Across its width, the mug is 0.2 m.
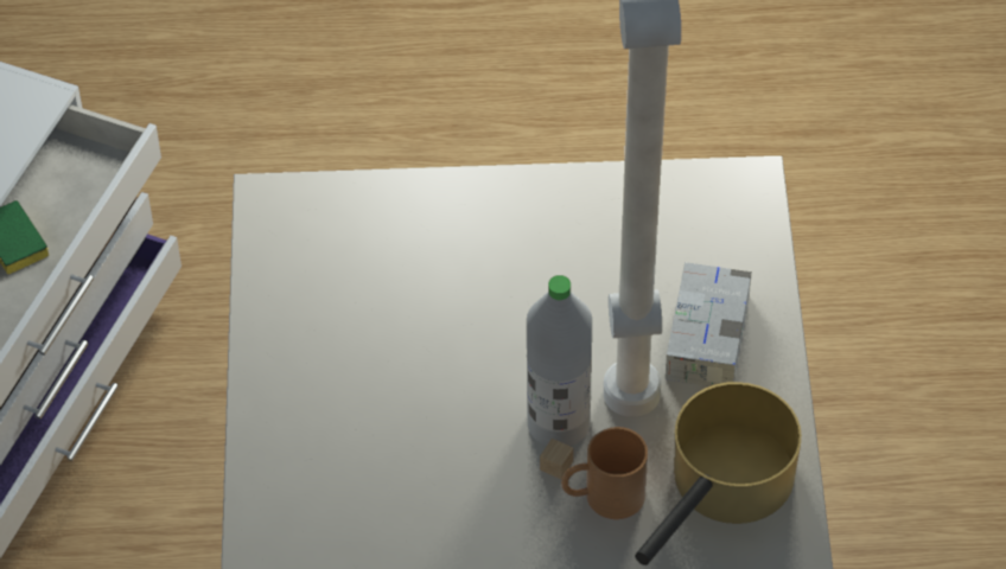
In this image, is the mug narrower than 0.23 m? yes
